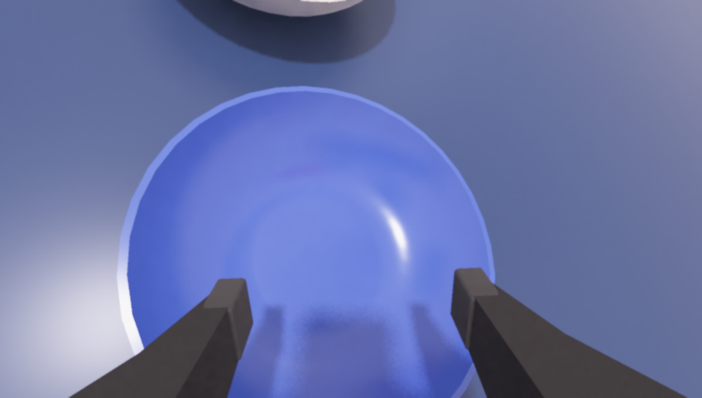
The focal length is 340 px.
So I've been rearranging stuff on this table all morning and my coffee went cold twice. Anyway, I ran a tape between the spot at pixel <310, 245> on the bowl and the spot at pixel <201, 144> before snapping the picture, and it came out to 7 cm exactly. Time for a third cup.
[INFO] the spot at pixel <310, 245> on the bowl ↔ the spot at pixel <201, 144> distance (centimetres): 7
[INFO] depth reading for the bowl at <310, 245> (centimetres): 17
